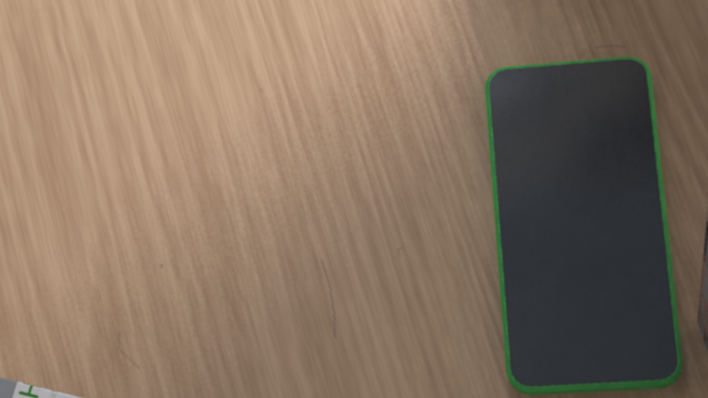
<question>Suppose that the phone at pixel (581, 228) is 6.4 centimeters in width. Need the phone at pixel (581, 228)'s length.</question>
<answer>Approximately 13.2 centimeters</answer>
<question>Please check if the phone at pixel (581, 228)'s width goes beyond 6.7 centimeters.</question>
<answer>Nope</answer>
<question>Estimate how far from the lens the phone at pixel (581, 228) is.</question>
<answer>Approximately 83.4 centimeters</answer>
